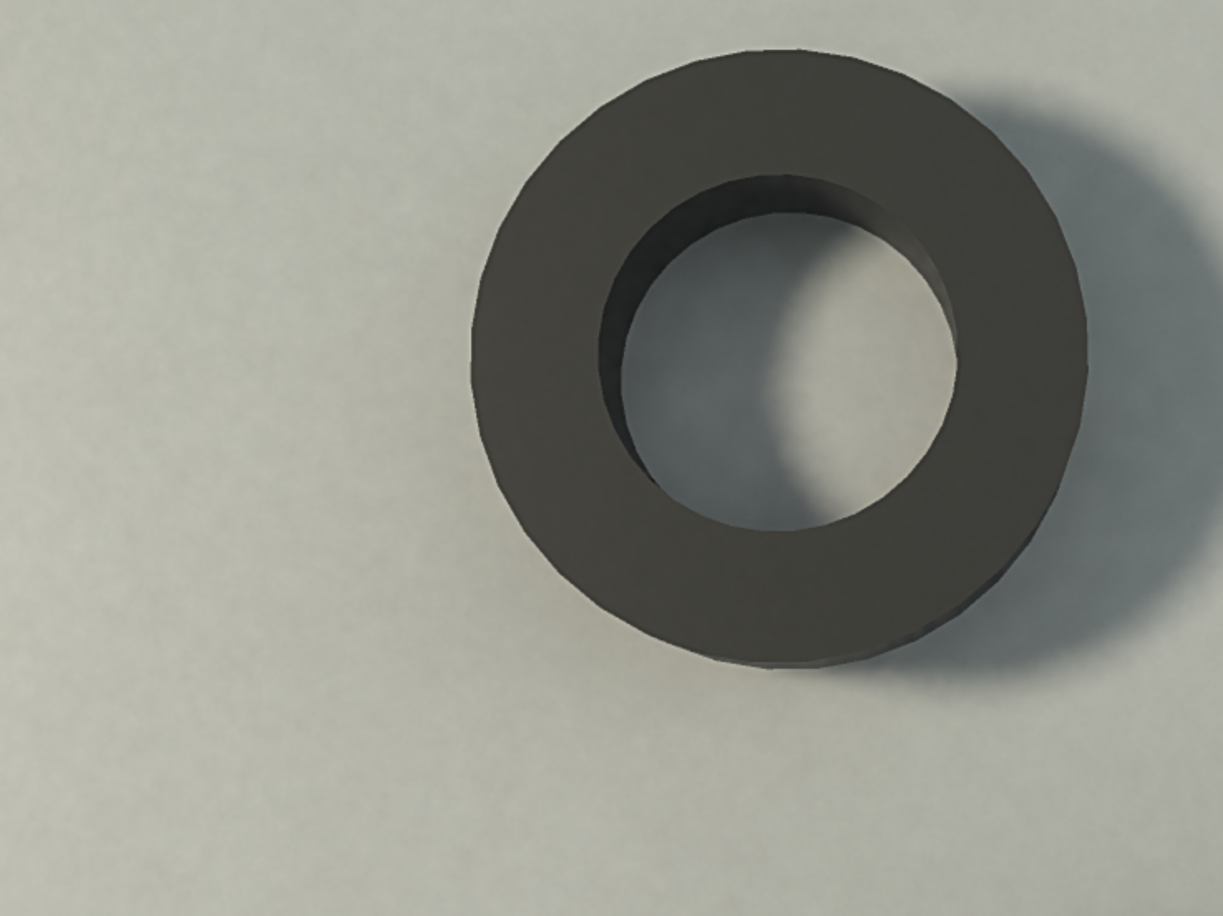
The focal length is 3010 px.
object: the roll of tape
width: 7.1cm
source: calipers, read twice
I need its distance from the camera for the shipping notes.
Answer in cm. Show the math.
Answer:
Physical span ~ 7.1 cm (given)
Endpoints: (488, 260), (1069, 453)
Apparent span = sqrt((1069 - 488)**2 + (453 - 260)**2) = 612 px
Depth = focal length * physical span / apparent span = 3010 * 7.1 / 612 = 34.9 cm
